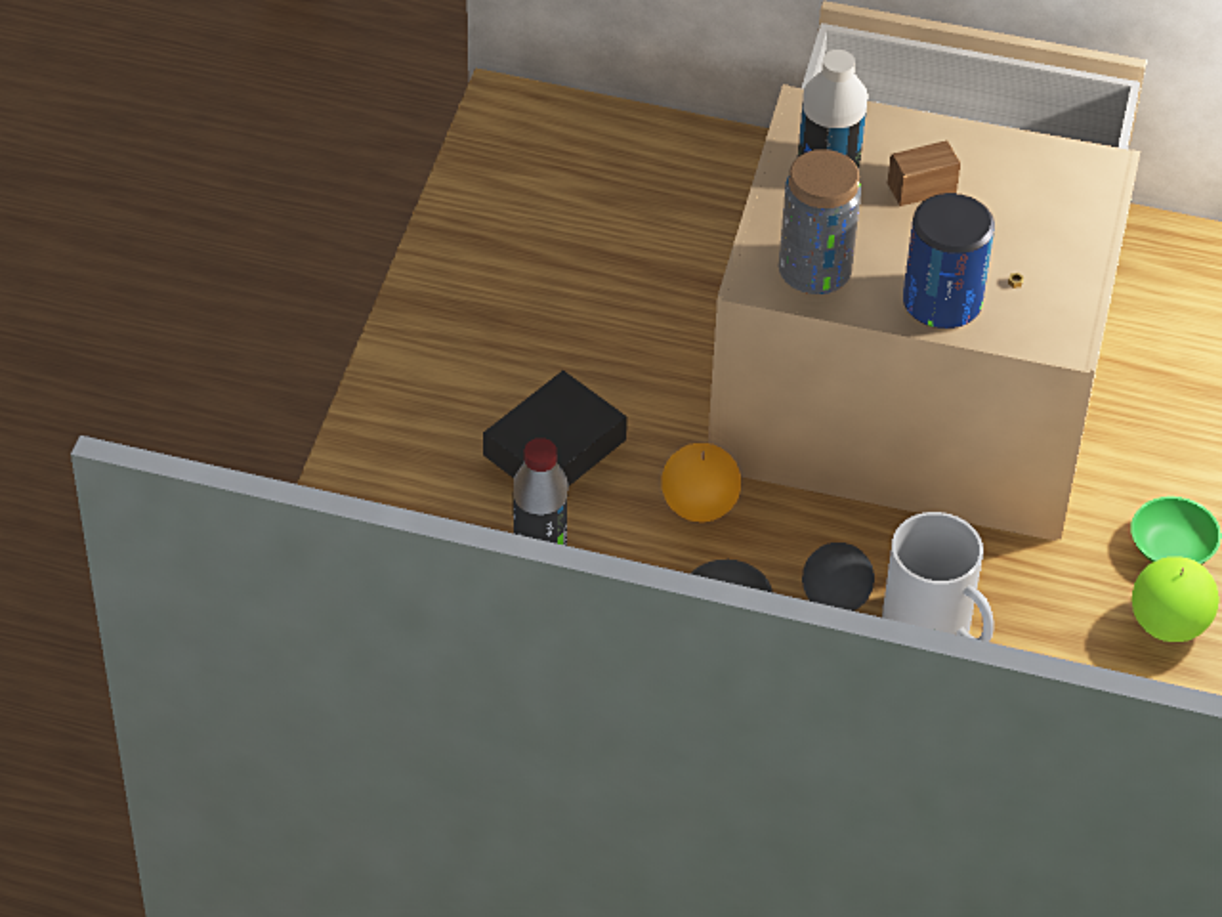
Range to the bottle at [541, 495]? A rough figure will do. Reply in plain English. The distance between the lens and the bottle at [541, 495] is 3.1 m.
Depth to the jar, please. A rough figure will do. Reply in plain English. Along the camera's viewing axis, the jar is 3 m out.
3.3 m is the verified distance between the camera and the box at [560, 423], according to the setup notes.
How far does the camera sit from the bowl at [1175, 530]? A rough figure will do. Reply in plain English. The bowl at [1175, 530] has a depth from the camera of 3.3 m.
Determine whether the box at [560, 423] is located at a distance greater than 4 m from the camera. no
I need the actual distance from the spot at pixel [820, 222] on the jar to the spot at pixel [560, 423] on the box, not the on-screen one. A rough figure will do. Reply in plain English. In the real scene, the spot at pixel [820, 222] on the jar and the spot at pixel [560, 423] on the box are separated by 0.4 m, point to point.
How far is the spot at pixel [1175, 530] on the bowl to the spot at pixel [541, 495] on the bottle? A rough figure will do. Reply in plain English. The direct distance between the spot at pixel [1175, 530] on the bowl and the spot at pixel [541, 495] on the bottle works out to 0.6 m.
